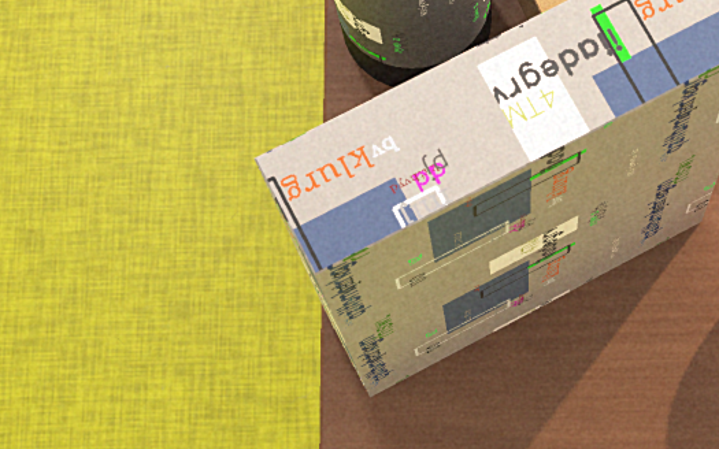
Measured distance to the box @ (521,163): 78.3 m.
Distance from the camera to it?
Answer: That 78.3 m doesn't fit this picture. I'd estimate 78.3 centimeters.
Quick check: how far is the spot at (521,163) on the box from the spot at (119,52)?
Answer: About 107.8 centimeters.
